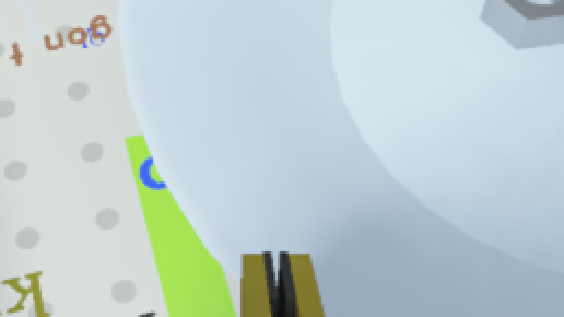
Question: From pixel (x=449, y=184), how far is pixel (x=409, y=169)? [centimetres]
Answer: around 0.8 centimetres

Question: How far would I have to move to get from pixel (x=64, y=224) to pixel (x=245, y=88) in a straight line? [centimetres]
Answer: around 4.7 centimetres

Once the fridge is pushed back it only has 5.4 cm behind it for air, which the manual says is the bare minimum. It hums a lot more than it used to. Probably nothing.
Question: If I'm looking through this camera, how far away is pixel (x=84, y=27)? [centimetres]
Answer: around 21.4 centimetres

